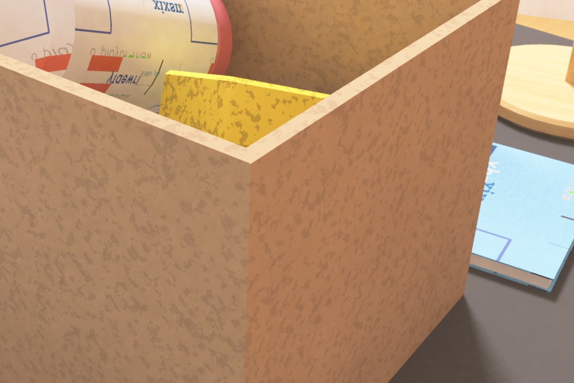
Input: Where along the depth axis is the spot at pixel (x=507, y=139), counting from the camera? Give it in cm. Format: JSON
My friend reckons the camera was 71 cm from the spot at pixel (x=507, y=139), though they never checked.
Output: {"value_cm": 63.5}
